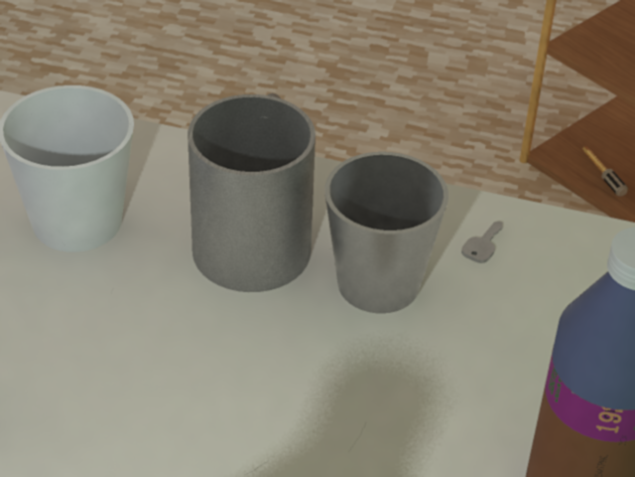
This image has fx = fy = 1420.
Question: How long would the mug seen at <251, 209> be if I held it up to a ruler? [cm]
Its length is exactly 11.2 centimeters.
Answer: 11.2 centimeters.

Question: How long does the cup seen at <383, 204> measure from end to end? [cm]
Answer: About 8.9 centimeters.

